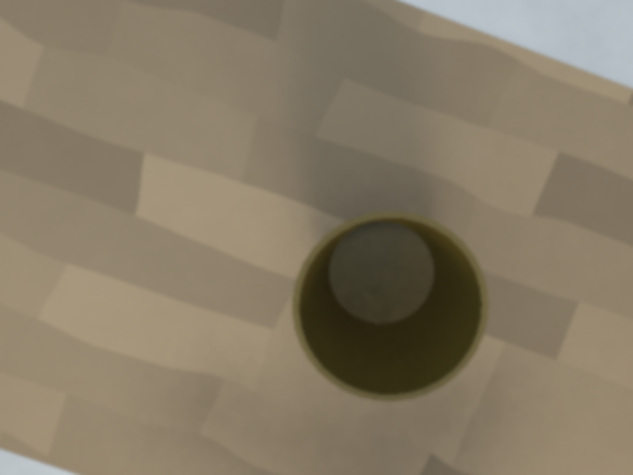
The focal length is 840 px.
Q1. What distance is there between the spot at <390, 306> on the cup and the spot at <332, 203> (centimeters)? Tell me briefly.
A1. 6.3 centimetres or so.

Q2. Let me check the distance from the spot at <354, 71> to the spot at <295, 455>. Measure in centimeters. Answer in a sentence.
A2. I get 21.2 centimetres.

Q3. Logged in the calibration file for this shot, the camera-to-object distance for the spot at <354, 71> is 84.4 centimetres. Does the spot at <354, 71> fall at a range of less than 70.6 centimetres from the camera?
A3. no

